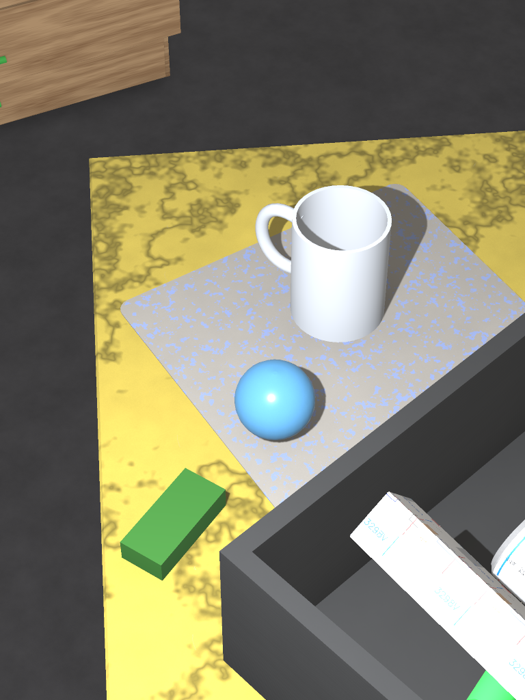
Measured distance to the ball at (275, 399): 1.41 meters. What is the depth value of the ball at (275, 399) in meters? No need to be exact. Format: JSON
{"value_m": 1.41}
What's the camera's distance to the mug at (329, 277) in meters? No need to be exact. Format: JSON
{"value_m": 1.48}
